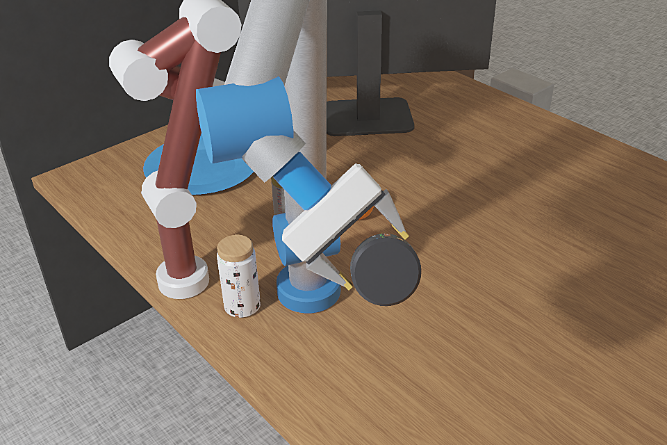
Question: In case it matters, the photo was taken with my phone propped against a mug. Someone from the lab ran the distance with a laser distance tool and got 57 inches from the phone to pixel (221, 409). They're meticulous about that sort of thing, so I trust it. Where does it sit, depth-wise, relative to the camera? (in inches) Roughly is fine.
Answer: 57 inches.

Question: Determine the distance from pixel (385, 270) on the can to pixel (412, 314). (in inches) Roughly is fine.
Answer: 13 inches.

